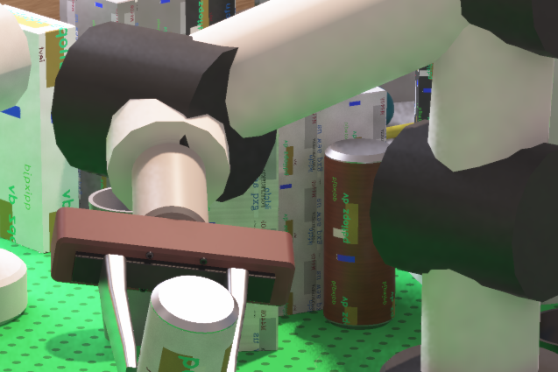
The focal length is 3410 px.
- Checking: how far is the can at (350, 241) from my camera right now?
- Somewhere near 2.49m.
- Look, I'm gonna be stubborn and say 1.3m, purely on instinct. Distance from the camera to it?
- Approximately 2.49m.
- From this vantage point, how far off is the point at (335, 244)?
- Depth: 2.5m.
